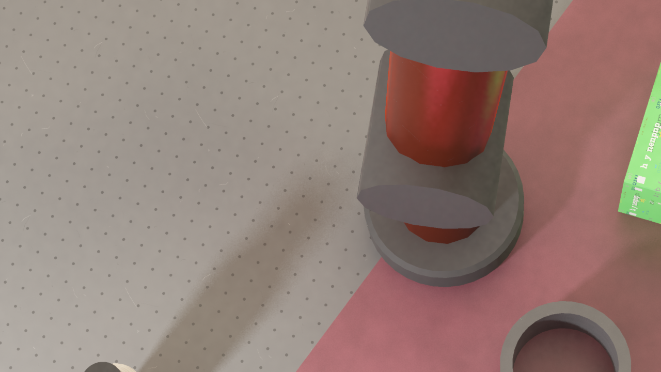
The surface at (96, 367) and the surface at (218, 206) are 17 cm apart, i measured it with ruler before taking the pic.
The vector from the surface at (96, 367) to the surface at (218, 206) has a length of 17 cm.
